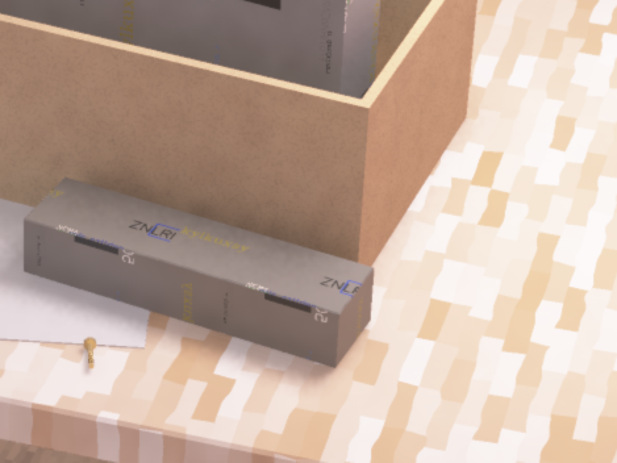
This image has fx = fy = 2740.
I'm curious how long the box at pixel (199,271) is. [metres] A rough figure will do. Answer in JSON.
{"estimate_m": 0.2}

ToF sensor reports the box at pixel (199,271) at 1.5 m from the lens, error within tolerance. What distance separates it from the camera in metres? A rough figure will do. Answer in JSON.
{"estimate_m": 1.5}

